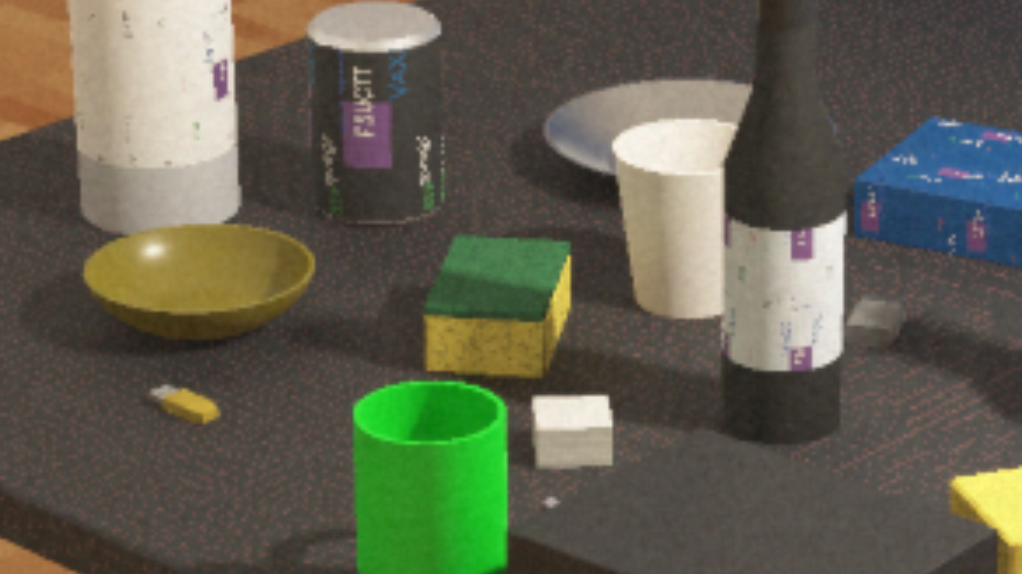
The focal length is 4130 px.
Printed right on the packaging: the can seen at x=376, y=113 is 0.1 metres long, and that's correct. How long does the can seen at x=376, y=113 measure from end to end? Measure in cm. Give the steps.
Physical size ≈ 10.0 cm (from the question)
So the length is 10.0 cm.
